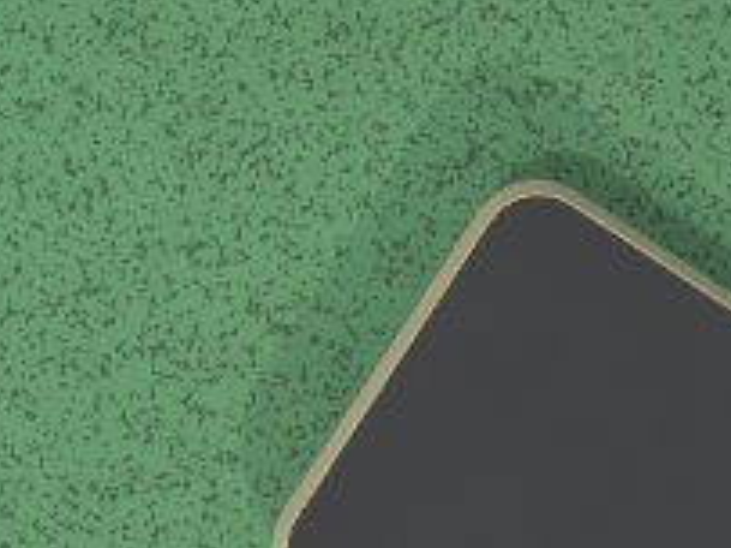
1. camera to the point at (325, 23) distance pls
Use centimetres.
25.6 cm
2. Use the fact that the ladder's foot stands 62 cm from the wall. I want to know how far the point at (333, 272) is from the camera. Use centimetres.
25.9 cm
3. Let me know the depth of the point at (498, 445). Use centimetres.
25.4 cm
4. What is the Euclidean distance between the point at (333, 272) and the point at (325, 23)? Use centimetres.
3.4 cm
